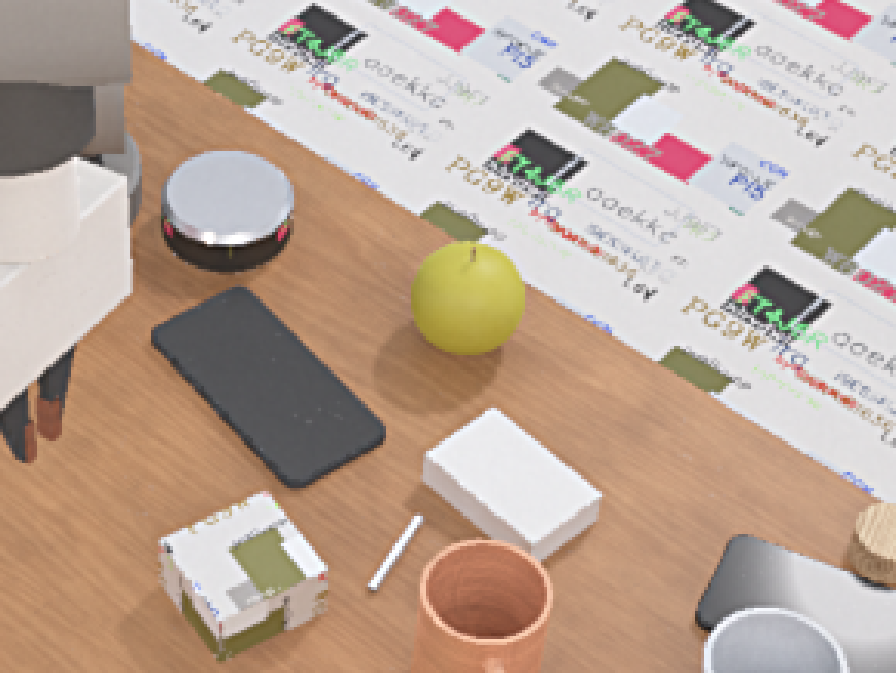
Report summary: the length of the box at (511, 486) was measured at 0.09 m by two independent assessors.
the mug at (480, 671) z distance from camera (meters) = 1.24
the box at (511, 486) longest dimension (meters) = 0.09
